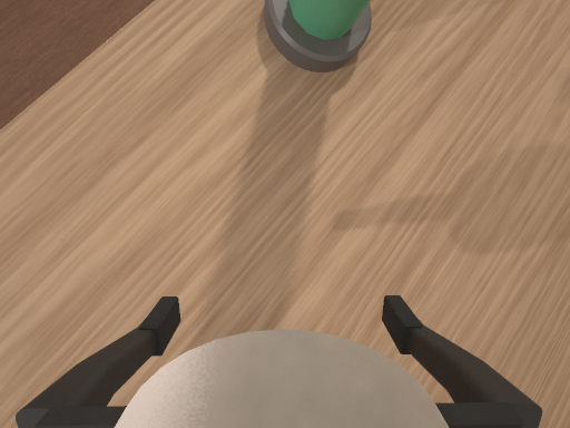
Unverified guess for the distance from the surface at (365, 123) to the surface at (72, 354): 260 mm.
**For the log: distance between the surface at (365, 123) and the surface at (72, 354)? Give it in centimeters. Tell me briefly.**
Just about 28.6 centimeters.

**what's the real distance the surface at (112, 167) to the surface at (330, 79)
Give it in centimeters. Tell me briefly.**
approx 18.8 centimeters

